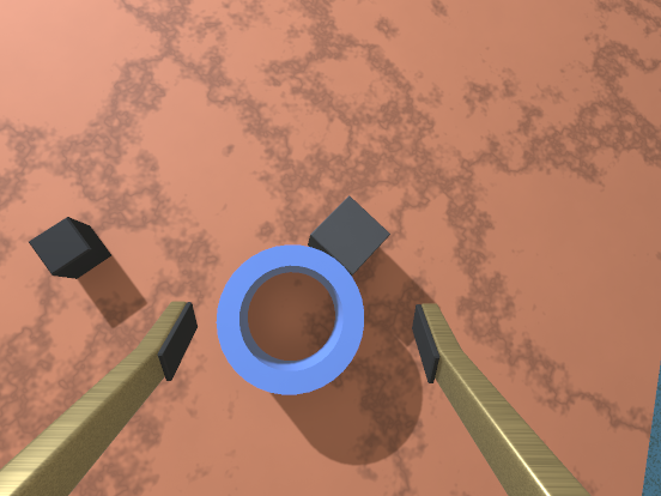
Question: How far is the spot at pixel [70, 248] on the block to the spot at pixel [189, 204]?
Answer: 9.4 centimeters

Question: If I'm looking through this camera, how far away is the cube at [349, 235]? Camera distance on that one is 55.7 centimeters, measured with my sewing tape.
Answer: 55.7 centimeters

